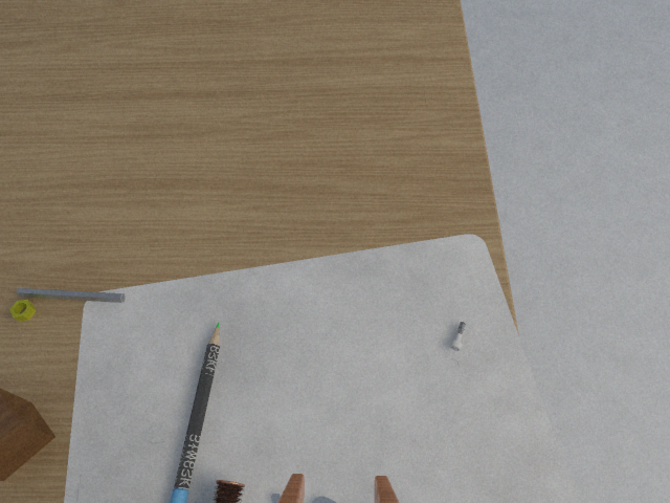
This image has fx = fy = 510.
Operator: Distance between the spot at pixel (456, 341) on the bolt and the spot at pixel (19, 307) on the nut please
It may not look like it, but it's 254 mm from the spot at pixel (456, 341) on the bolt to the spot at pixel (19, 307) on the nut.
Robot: Going straight from the spot at pixel (456, 341) on the bolt to the spot at pixel (19, 307) on the nut covers 254 mm.
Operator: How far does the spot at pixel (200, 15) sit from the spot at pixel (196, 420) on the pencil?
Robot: The spot at pixel (196, 420) on the pencil and the spot at pixel (200, 15) are 342 mm apart.
